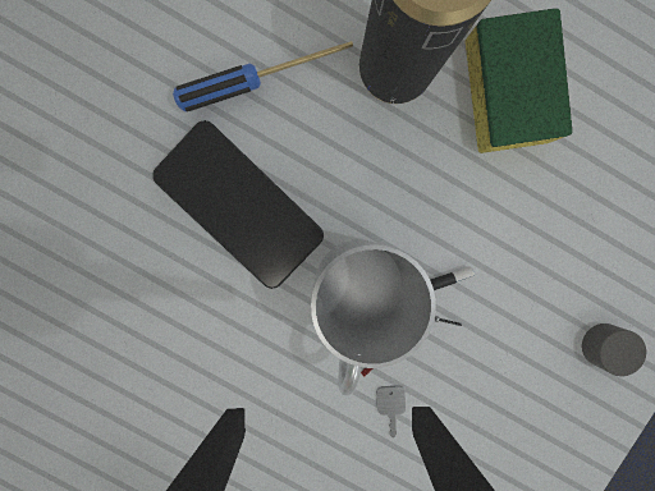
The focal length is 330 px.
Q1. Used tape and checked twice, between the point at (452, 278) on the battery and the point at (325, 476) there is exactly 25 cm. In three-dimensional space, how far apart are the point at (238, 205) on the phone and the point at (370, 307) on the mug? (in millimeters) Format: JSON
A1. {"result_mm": 168}

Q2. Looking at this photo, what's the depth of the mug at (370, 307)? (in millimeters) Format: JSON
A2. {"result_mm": 340}

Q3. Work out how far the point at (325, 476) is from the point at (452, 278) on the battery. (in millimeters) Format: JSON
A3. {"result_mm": 250}

